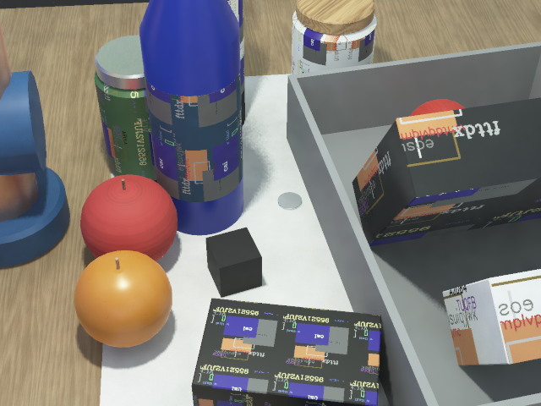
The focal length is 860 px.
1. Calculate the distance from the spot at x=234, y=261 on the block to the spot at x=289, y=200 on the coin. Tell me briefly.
Approximately 12 cm.
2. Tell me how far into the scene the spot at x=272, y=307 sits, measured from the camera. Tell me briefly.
About 61.1 cm from the camera.
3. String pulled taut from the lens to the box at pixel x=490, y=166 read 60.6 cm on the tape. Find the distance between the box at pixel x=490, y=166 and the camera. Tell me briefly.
The camera is 60.6 cm from the box at pixel x=490, y=166.
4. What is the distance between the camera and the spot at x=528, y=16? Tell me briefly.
Depth: 101.8 cm.
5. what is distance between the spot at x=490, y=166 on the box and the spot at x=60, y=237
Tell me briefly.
I get 36.9 cm.
